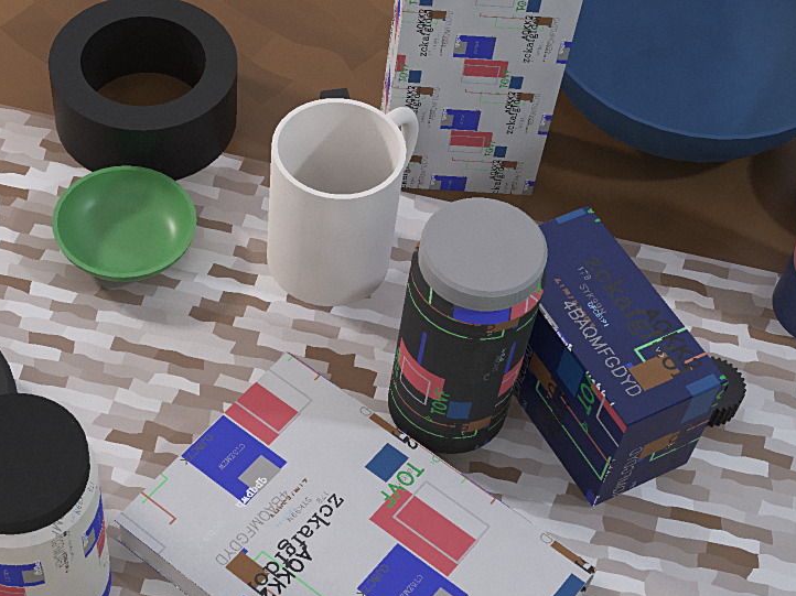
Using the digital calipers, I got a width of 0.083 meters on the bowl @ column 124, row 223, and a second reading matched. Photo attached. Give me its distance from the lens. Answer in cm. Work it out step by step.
Actual size = 8.3 cm, as given
Opposite edges: (52, 223), (195, 223)
Apparent size = 195 - 52 = 143 px
Focal length ≈ 1520 px
Distance from the camera = focal length · actual size / apparent size = 1520 · 8.3 / 143 = 88.2 cm
